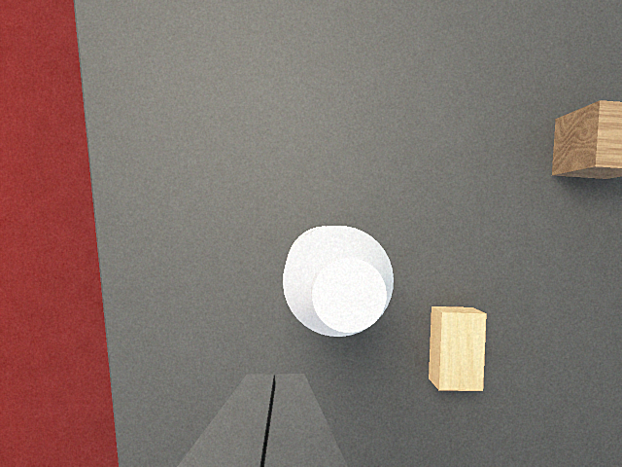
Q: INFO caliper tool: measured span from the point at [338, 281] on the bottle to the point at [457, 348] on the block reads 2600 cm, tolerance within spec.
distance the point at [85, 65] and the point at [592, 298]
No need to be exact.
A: 42 cm
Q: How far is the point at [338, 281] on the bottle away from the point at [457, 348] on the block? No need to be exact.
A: Roughly 16 cm. The 2600 cm figure must have the wrong number or unit.
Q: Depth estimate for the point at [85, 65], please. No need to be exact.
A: 28 cm
